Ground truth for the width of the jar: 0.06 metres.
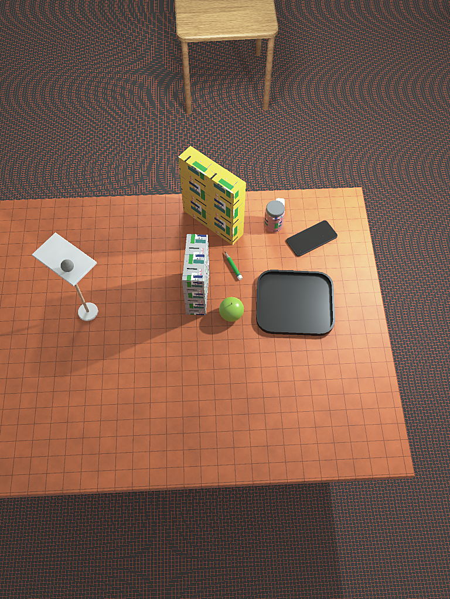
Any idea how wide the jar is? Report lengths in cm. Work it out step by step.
Actual span = 6.0 cm (from the question)
No estimate is needed, so the answer is 6.0 cm.
